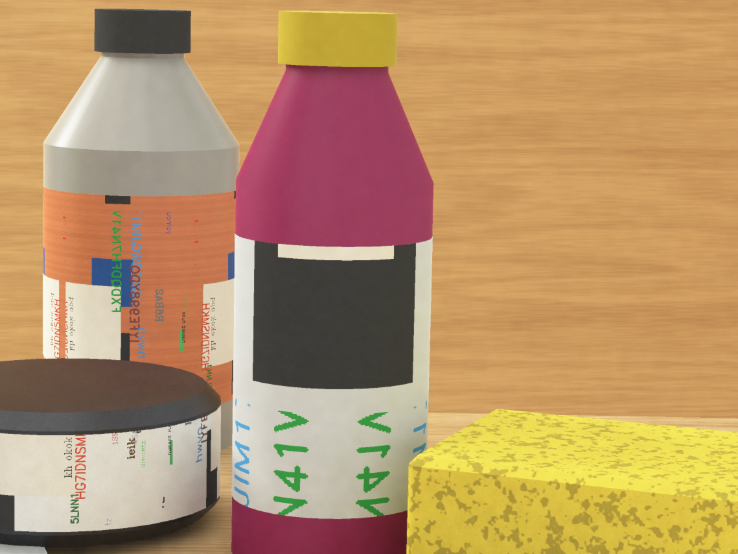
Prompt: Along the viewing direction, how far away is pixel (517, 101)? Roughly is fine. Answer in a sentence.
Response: Pixel (517, 101) has a depth from the camera of 116in.

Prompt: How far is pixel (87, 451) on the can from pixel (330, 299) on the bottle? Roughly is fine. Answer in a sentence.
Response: As the crow flies, pixel (87, 451) on the can to pixel (330, 299) on the bottle is 3in.

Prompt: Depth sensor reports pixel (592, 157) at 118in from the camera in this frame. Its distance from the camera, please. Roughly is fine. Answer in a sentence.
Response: The distance between the lens and pixel (592, 157) is 118in.

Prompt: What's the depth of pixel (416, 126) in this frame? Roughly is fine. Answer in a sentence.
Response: Seen from the camera, pixel (416, 126) lies at a depth of 116in.

